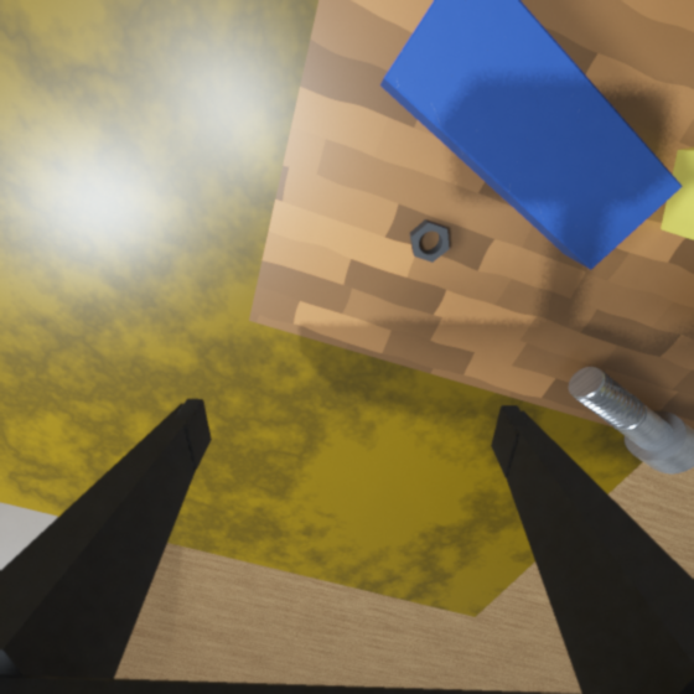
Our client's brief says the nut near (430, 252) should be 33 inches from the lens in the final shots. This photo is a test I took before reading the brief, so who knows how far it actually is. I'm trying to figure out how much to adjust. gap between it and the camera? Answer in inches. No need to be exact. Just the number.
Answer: 7
